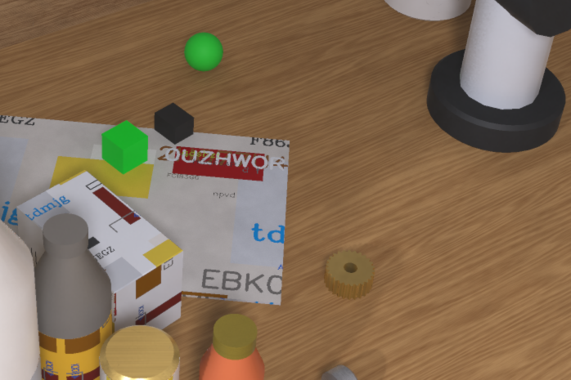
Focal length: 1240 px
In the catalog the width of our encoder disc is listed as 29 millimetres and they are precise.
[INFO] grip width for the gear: 41 millimetres.
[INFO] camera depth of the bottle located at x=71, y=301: 834 millimetres.
